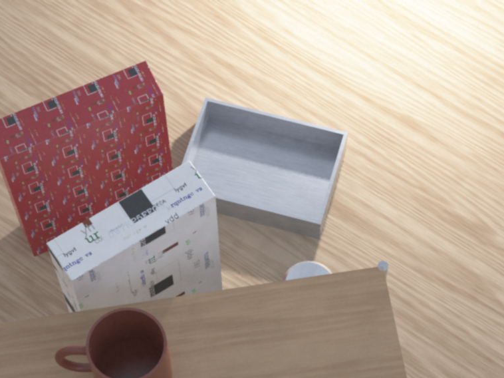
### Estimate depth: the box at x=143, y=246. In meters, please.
~1.56m

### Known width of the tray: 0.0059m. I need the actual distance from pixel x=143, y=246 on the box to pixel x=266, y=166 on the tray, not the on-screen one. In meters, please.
~0.4m

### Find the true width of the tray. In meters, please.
That 0.0059m doesn't fit this picture. I'd estimate 0.2m.

